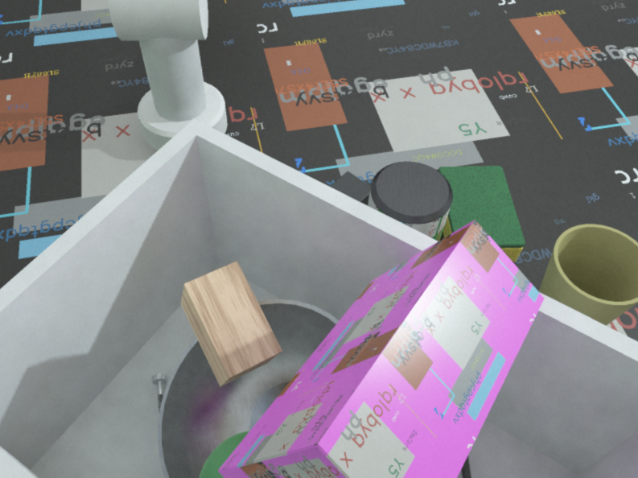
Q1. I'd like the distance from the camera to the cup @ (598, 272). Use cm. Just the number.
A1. 53.8

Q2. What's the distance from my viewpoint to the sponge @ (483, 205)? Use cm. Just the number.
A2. 59.6

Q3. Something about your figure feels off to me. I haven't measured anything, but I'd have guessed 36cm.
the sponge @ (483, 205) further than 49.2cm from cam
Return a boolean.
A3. true

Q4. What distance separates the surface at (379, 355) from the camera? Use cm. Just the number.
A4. 25.7

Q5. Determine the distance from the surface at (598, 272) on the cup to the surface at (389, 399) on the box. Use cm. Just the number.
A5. 36.2

